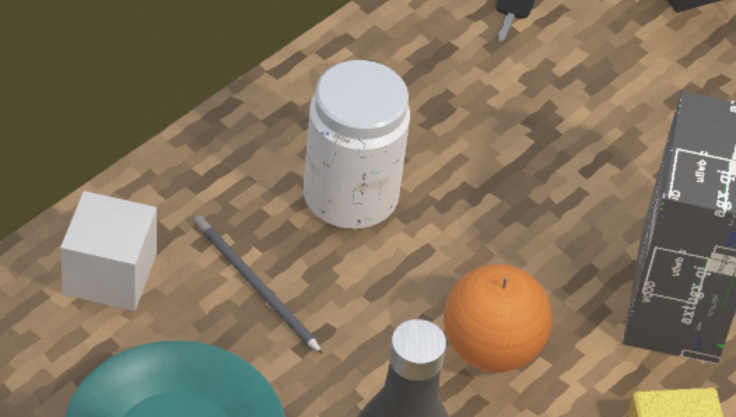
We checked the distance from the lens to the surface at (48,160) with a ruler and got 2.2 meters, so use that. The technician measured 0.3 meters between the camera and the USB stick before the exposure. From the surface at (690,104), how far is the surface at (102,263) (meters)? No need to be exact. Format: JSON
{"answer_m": 0.3}

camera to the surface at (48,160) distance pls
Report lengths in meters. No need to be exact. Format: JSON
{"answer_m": 2.2}

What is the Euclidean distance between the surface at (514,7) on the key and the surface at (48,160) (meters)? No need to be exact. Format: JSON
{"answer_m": 0.8}

